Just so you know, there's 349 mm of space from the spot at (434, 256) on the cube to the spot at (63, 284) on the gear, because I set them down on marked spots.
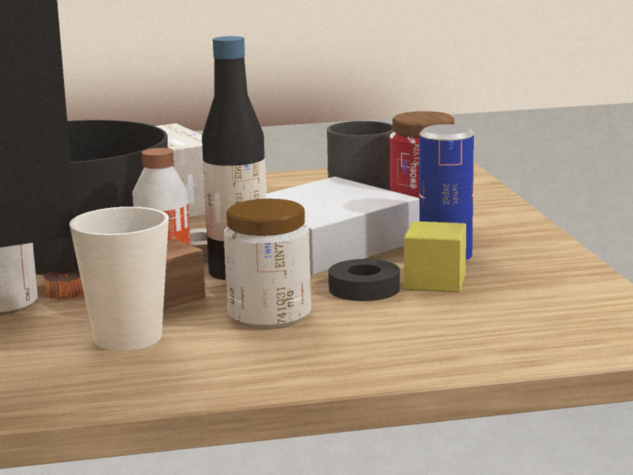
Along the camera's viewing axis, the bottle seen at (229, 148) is 1218 mm out.
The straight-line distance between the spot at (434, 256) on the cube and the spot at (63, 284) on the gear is 349 mm.
